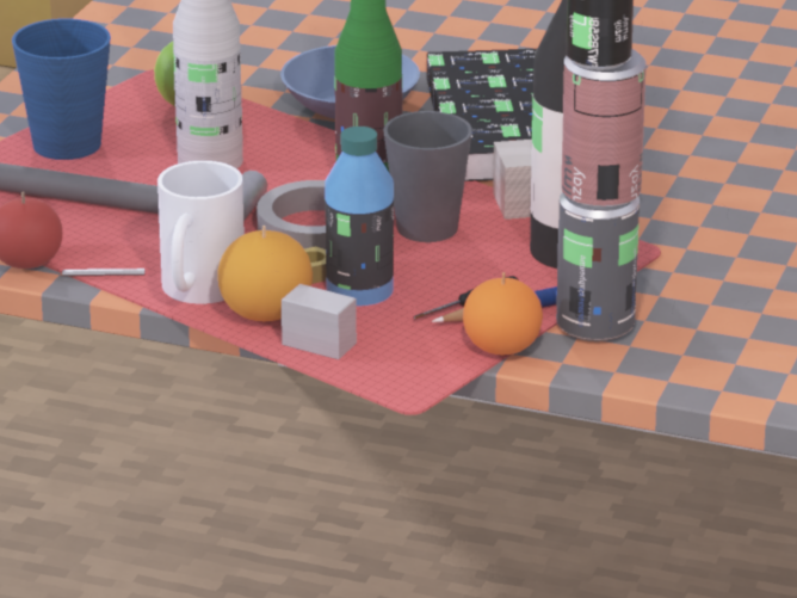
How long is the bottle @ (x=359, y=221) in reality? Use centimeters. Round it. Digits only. 15
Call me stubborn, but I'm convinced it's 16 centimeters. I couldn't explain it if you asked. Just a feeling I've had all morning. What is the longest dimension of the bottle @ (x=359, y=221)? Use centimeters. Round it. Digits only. 15
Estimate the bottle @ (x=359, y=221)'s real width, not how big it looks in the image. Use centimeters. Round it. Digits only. 6
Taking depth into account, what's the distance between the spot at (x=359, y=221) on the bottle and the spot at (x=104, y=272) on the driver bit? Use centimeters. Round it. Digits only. 24
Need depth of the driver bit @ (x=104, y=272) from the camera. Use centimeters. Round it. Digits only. 264
